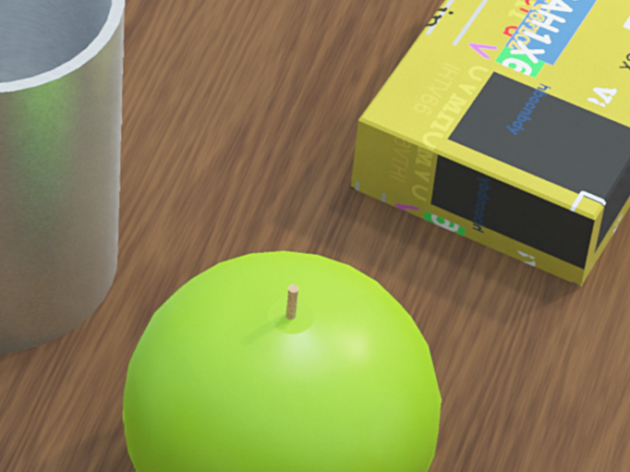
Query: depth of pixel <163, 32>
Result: 0.865 metres.
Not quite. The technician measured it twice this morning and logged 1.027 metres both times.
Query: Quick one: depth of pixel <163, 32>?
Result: 1.027 metres.
